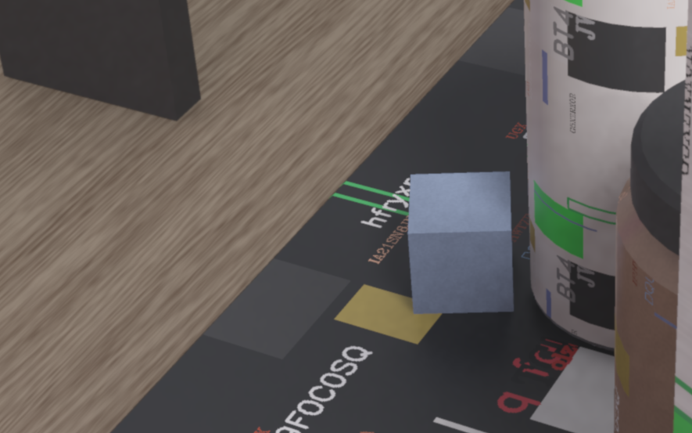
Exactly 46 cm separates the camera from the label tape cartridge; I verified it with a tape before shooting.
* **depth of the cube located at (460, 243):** 53 cm
